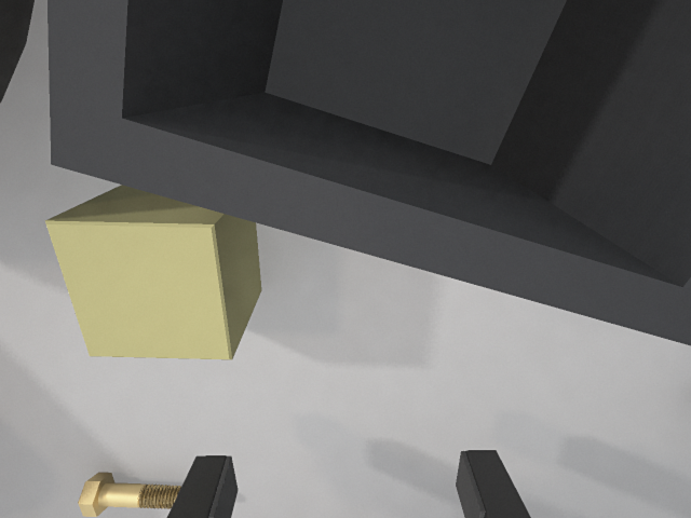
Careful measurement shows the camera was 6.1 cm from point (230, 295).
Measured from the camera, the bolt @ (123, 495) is 10.4 cm away.
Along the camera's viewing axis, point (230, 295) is 6.1 cm out.
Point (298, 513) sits 11.6 cm from the camera.
